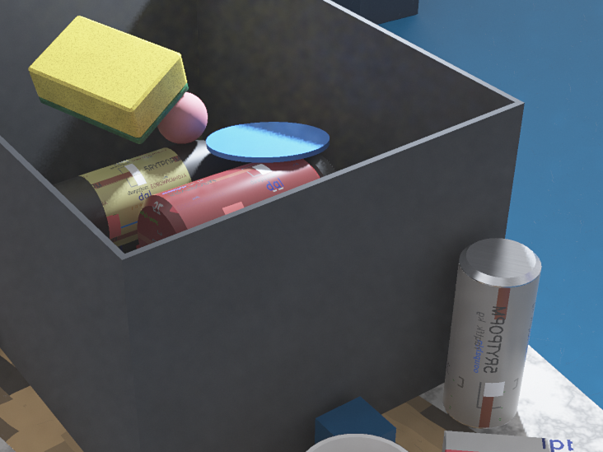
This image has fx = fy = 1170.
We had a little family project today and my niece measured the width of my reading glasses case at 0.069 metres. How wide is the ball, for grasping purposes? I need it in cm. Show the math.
Distance from the camera ≈ 89.5 cm
Opposite edges: (170, 140), (202, 103)
Size in the image = √((202 − 170)² + (140 − 103)²) = 49 px
Physical size = distance from the camera × size in the image ÷ focal length = 89.5 × 49 ÷ 1170 = 3.7 cm
